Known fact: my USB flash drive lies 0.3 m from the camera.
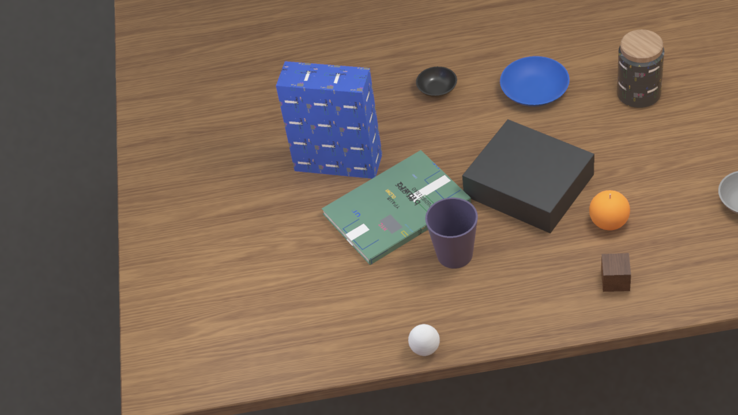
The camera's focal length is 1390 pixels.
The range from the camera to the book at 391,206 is 2.4 m.
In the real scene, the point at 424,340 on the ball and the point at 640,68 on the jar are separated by 0.7 m, point to point.
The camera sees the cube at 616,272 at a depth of 2.2 m.
